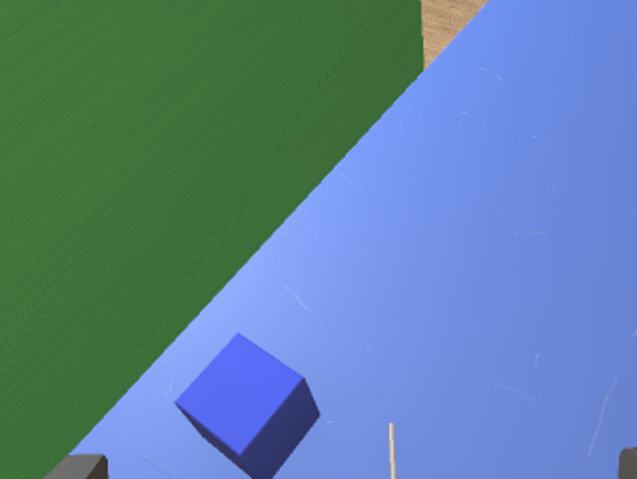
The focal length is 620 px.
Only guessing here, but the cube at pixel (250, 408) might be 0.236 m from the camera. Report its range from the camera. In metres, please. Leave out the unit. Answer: 0.318
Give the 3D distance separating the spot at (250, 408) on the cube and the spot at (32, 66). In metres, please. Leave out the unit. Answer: 0.47
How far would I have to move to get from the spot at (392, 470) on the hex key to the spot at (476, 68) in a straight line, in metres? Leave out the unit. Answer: 0.35
